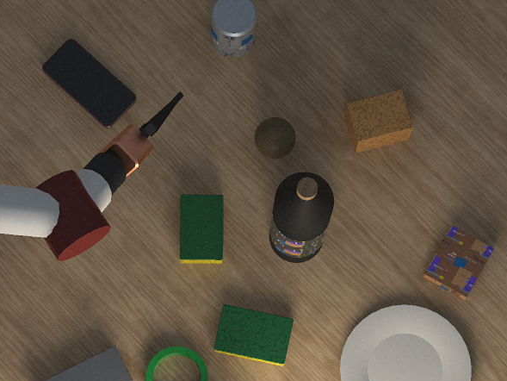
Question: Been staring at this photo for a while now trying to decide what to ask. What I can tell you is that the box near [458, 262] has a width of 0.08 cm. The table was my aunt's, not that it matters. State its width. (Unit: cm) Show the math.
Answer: 0.08 cm can't be right, so I'll go by the picture.
Distance from the camera ≈ 288.6 cm
Edges: (437, 251), (479, 274)
Size in pixels = √((479 − 437)² + (274 − 251)²) = 48 px
Focal length ≈ 1820 px
True size = distance from the camera × size in pixels / focal length = 288.6 × 48 / 1820 = 7.6 cm
